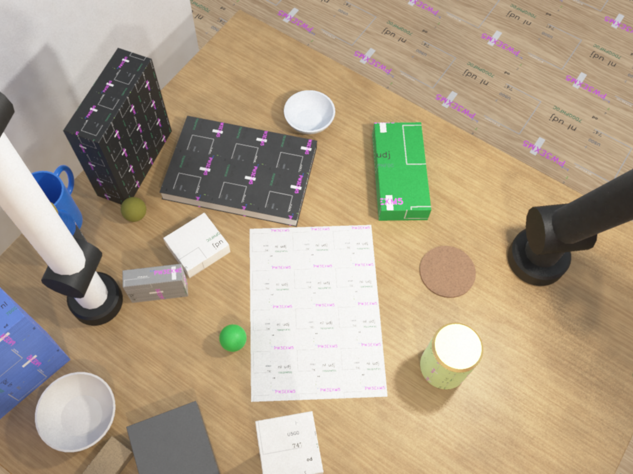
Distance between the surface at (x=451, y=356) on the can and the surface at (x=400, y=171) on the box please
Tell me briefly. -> Around 35.8 centimeters.
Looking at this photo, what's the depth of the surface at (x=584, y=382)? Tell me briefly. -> 108.2 centimeters or so.
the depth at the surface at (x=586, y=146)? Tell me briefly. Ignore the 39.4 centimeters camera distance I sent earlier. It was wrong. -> It's about 236.6 centimeters away.
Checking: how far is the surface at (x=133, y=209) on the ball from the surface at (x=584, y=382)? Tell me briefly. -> They're about 77.9 centimeters apart.
